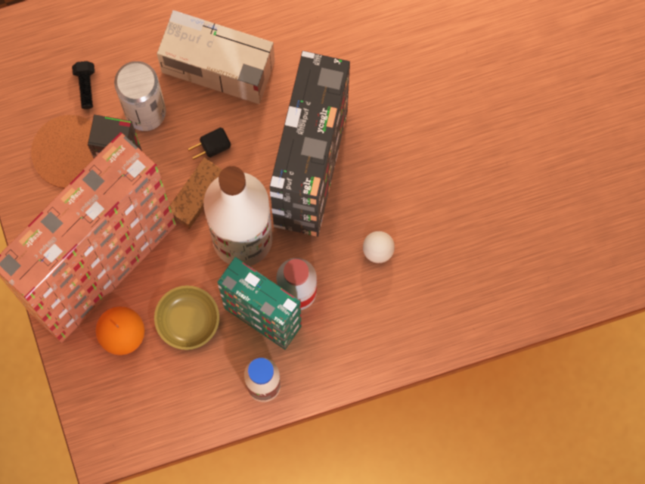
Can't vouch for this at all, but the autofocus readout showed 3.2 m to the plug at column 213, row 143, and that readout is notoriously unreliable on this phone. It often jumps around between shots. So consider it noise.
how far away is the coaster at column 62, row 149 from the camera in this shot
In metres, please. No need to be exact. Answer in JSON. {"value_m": 2.5}
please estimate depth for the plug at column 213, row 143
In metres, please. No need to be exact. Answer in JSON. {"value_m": 2.4}
